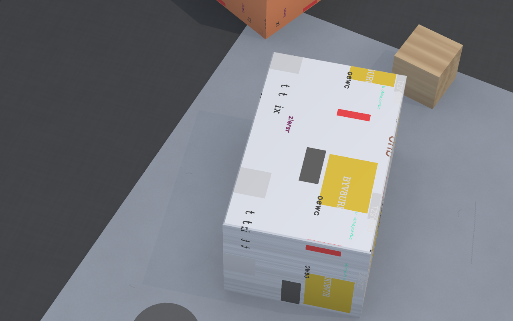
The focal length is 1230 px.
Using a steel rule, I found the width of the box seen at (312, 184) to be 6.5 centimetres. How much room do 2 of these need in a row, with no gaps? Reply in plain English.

That comes to 13 centimetres.

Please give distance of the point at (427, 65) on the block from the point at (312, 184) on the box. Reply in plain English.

A straight line from the point at (427, 65) on the block to the point at (312, 184) on the box would be 11.8 centimetres long.

